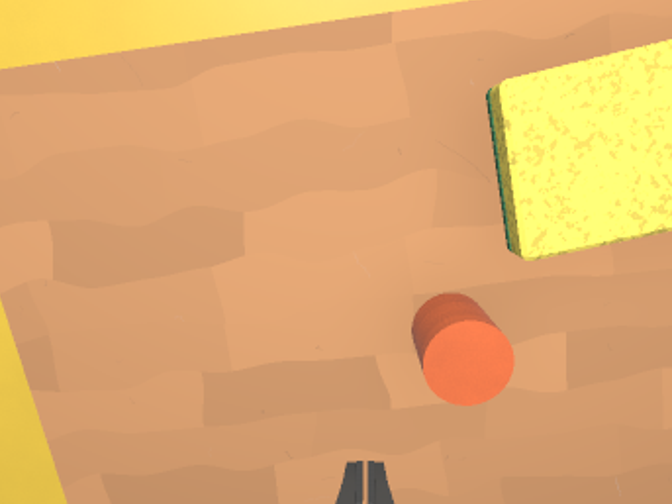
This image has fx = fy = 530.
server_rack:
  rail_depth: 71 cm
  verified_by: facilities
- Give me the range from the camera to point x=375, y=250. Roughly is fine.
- Maybe 24 cm.
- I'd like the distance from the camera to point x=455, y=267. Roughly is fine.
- Close to 24 cm.
